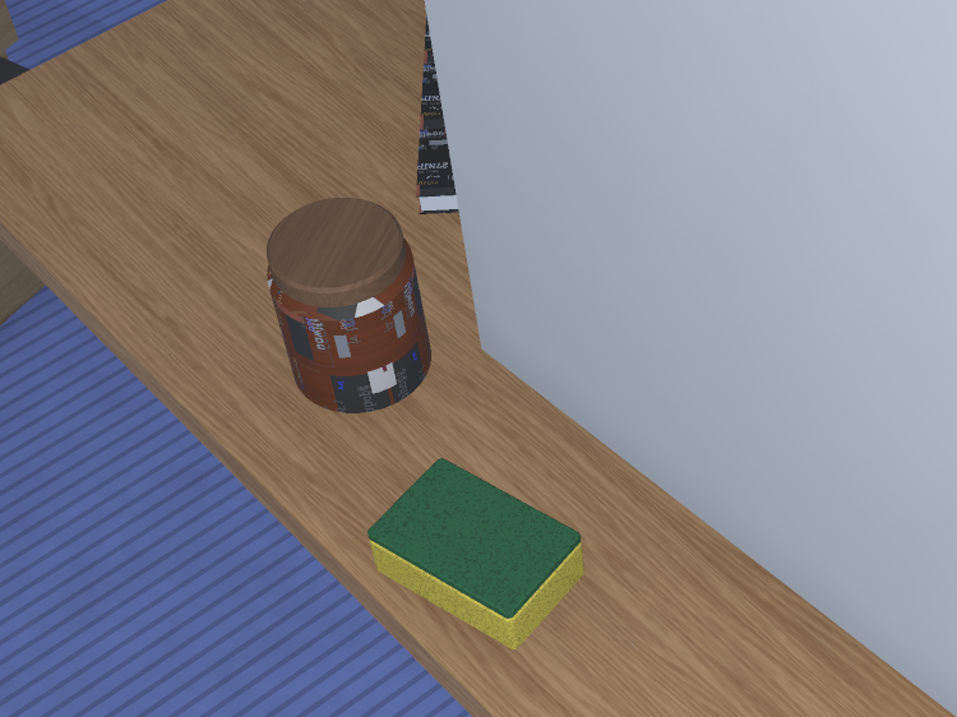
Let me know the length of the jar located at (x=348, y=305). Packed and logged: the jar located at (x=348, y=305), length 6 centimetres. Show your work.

Actual span ~ 6.0 cm, as given
So the length is 6.0 cm.
